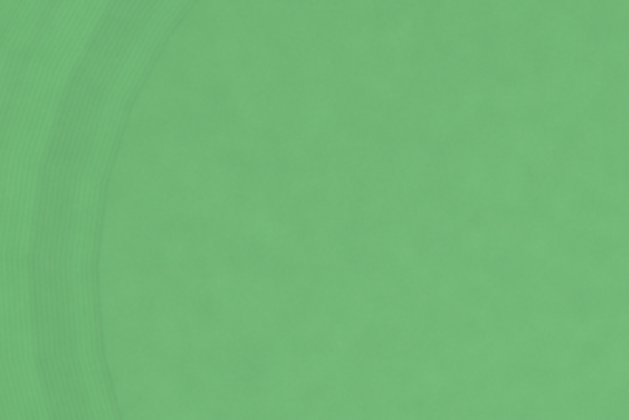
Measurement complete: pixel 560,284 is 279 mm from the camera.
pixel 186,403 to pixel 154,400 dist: 4 mm
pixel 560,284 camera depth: 279 mm
